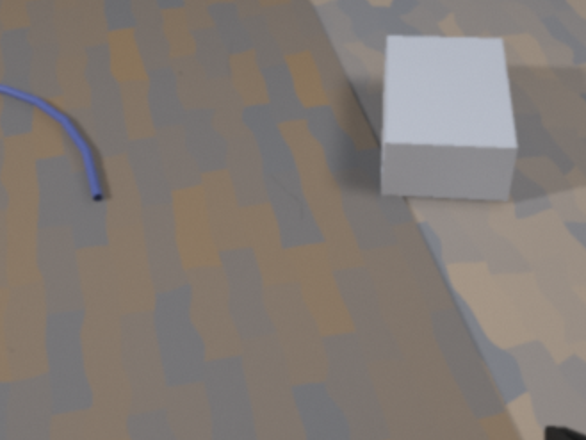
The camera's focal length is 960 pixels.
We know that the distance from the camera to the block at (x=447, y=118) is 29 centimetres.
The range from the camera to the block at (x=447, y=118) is 29 centimetres.
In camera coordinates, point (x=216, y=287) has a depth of 27.1 centimetres.
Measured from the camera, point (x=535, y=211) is 29.4 centimetres away.
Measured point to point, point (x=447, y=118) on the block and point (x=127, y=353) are 11.6 centimetres apart.
